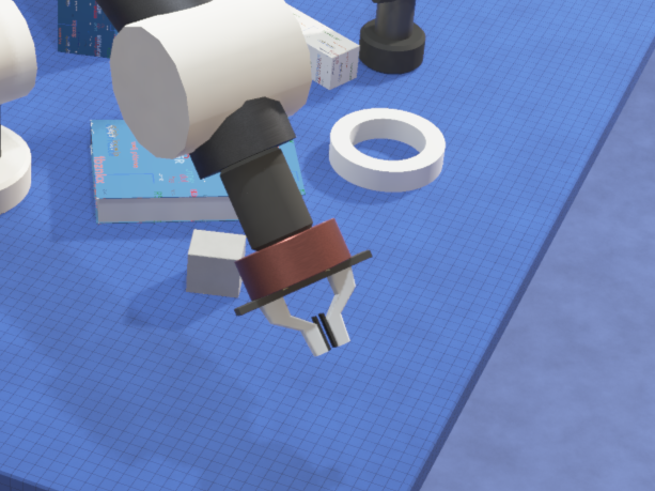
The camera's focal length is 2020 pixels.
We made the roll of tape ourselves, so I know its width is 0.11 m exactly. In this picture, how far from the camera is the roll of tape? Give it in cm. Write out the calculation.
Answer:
Real size = 11.0 cm (from the question)
Edges: (330, 144), (442, 155)
Apparent size = √((442 − 330)² + (155 − 144)²) = 113 px
Distance = focal length × real size / apparent size = 2020 × 11.0 / 113 = 196.6 cm
